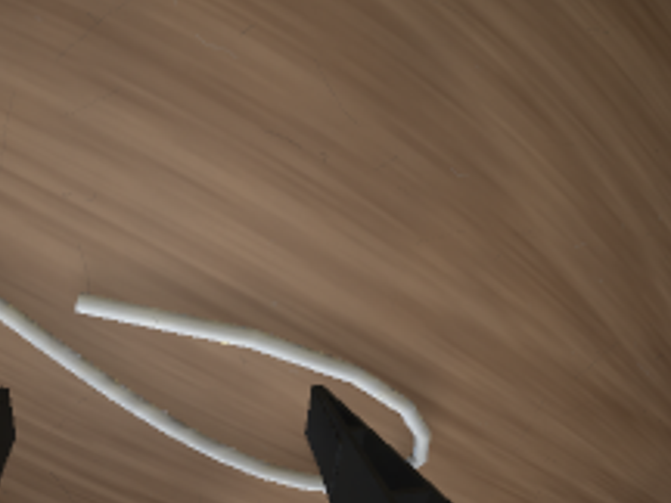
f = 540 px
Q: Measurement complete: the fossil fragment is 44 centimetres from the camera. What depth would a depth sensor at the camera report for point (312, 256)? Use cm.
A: 18.2 centimetres
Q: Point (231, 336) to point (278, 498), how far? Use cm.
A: 8.3 centimetres
